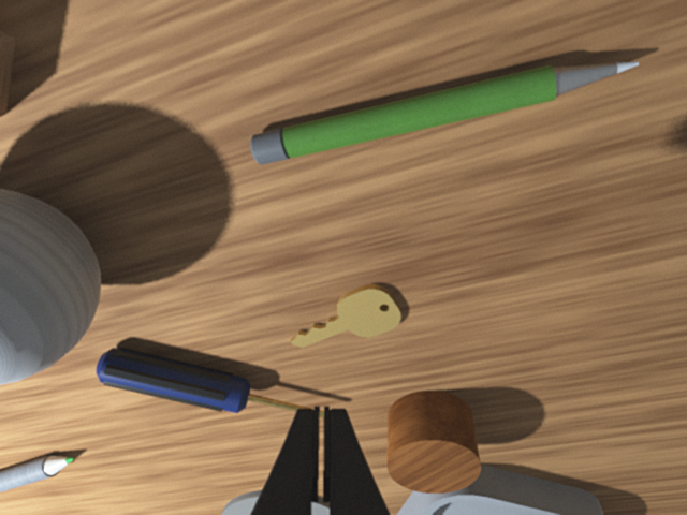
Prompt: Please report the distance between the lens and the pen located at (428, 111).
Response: The scene depth at the pen located at (428, 111) is 14.3 cm.

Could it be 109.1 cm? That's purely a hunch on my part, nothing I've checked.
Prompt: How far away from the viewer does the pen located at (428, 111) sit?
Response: The distance between the lens and the pen located at (428, 111) is 14.3 cm.

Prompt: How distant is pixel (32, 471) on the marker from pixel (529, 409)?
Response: The vector from pixel (32, 471) on the marker to pixel (529, 409) has a length of 27.4 cm.

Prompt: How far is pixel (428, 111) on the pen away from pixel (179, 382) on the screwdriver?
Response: The Euclidean distance from pixel (428, 111) on the pen to pixel (179, 382) on the screwdriver measures 15.7 cm.

